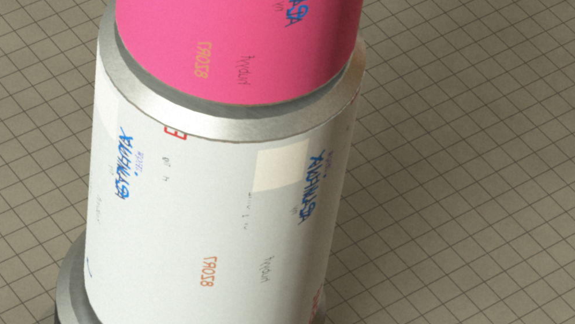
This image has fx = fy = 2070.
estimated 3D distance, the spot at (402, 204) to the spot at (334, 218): 12.4 cm.
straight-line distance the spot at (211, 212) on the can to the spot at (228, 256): 1.9 cm.
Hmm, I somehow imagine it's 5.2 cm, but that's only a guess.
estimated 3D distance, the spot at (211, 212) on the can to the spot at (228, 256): 1.9 cm.
